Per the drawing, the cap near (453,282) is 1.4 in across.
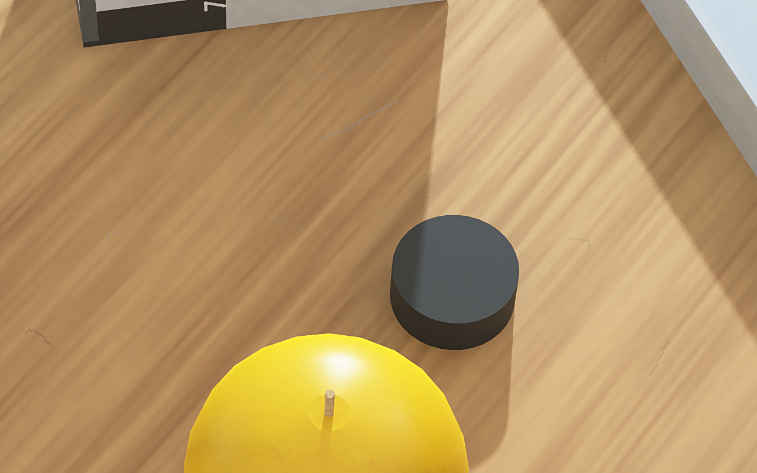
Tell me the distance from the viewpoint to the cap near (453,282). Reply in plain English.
The camera is 30 in from the cap near (453,282).
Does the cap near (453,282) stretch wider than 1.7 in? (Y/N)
N
